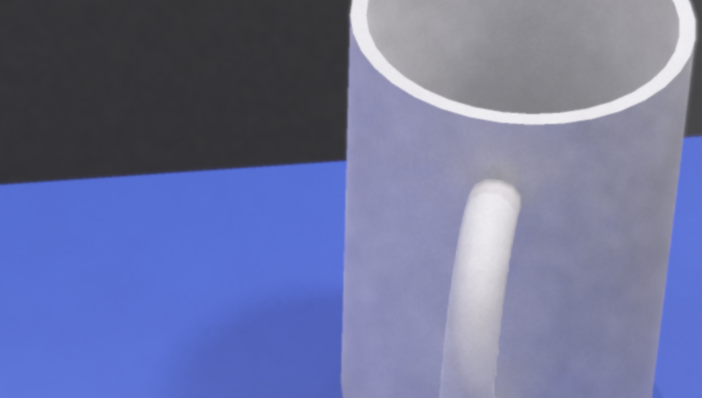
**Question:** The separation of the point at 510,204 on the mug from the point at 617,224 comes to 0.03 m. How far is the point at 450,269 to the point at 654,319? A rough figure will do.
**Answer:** 0.05 m

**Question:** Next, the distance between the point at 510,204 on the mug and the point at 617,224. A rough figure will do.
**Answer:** 0.03 m

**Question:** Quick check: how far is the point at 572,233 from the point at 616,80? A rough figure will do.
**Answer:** 0.05 m

